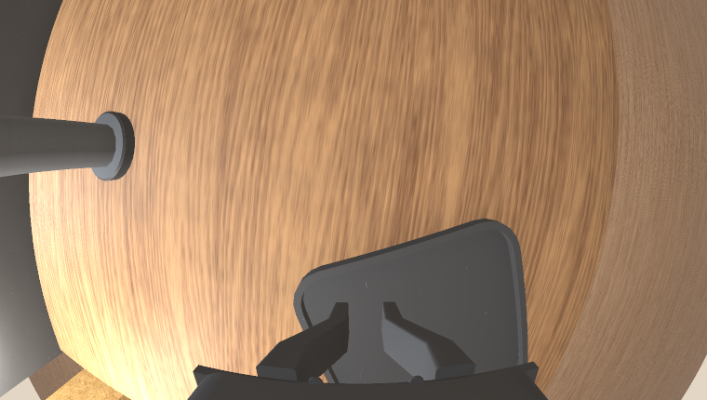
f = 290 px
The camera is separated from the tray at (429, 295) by 284 millimeters.
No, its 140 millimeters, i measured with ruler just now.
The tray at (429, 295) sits 140 millimeters from the camera.
